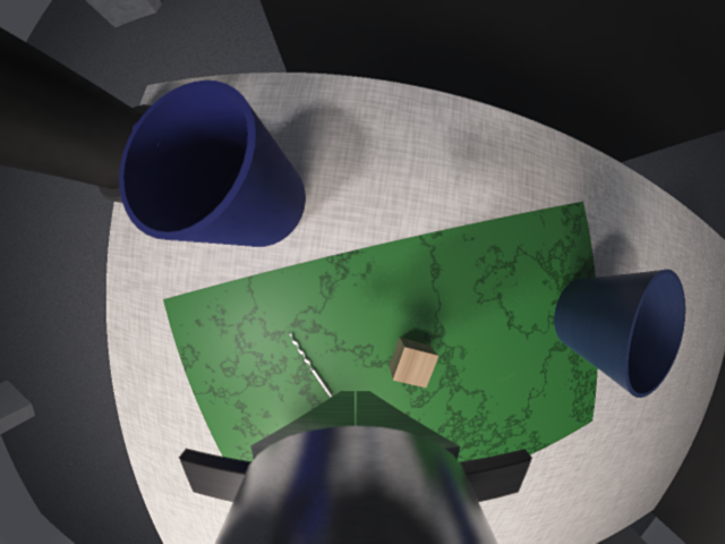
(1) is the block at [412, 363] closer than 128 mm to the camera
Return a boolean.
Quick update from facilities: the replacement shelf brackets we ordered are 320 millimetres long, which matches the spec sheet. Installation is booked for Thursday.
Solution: false
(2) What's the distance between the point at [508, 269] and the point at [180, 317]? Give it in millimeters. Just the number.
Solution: 263
